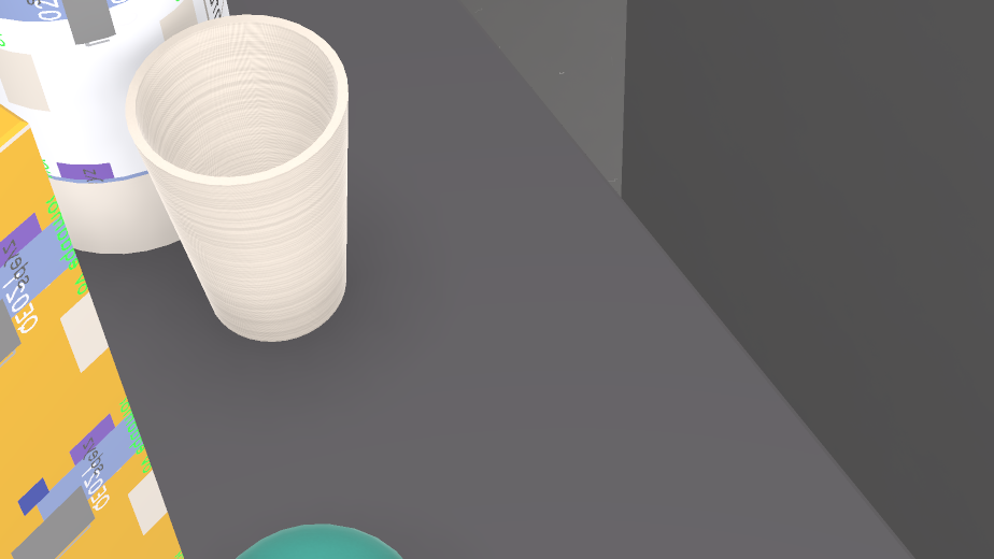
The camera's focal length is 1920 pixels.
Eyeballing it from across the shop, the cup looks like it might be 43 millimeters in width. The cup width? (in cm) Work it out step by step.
Depth ≈ 57.2 cm
Endpoints: (170, 216), (346, 134)
Apparent size = sqrt((346 - 170)^2 + (216 - 134)^2) = 194 px
Actual size = depth * apparent size / focal length = 57.2 * 194 / 1920 = 5.8 cm
